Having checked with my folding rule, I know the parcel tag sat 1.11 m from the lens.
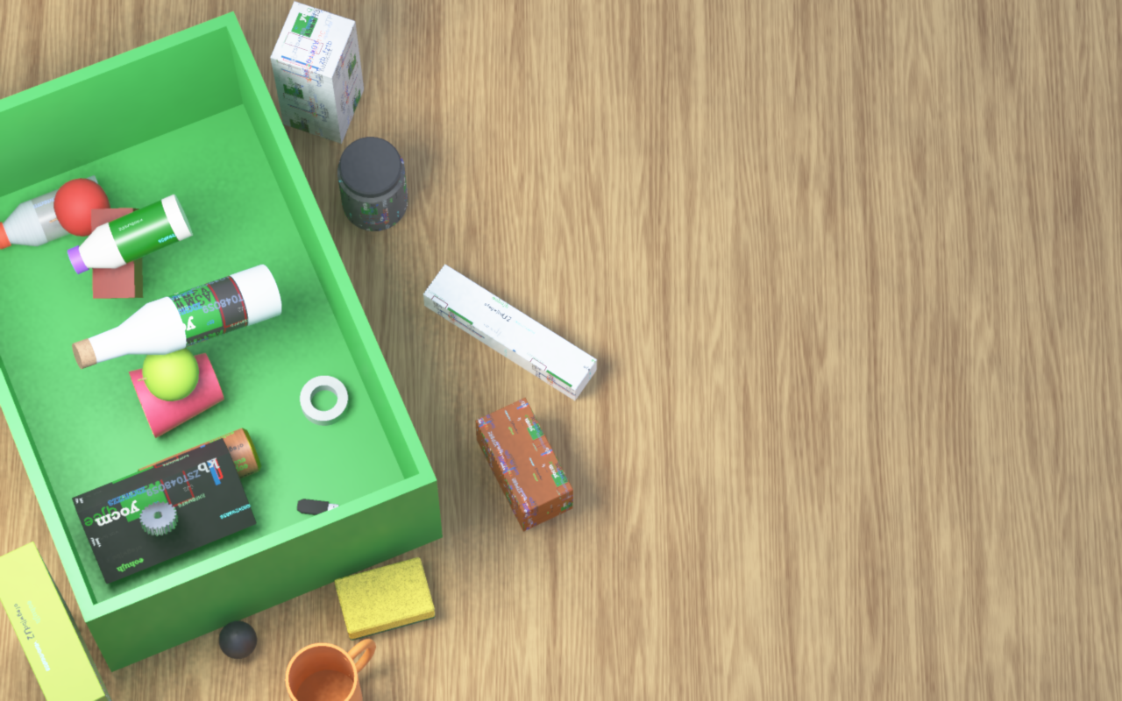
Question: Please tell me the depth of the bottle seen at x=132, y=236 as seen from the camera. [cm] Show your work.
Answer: Physical size ≈ 5.0 cm
Opposite edges: (119, 217), (136, 258)
Size in pixels = √((136 − 119)² + (258 − 217)²) = 44 px
Focal length ≈ 3280 px
Depth = focal length × physical size / size in pixels = 3280 × 5.0 / 44 = 372.7 cm
